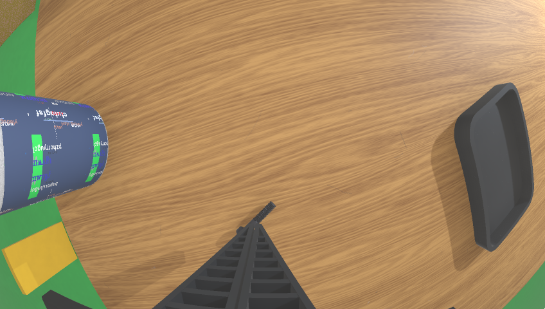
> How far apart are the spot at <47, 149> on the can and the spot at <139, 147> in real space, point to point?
approximately 77 millimeters
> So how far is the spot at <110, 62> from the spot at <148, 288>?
approximately 208 millimeters
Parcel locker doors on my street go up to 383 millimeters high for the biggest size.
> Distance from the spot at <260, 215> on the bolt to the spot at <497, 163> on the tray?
approximately 267 millimeters
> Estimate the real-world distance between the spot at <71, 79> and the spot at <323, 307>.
approximately 322 millimeters
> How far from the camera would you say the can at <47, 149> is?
approximately 92 millimeters
